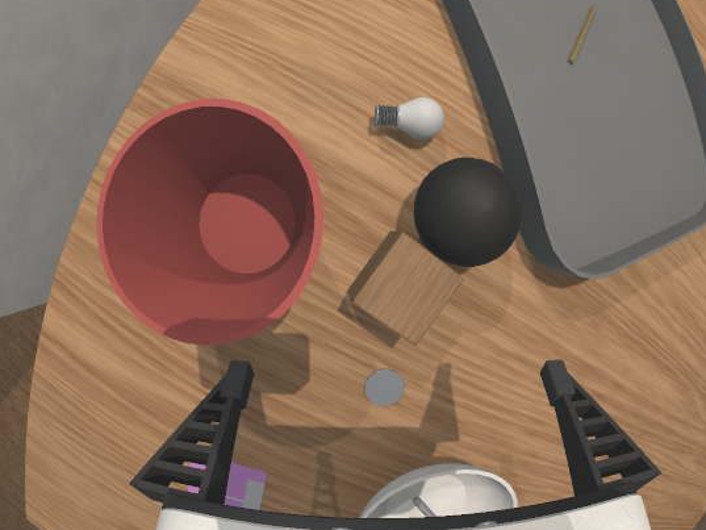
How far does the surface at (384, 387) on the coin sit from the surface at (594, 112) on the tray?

My estimate is 0.24 m.

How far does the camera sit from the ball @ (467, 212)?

About 0.16 m from the camera.

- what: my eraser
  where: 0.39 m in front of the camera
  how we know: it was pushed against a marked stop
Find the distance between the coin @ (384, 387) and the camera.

That's 0.22 m.

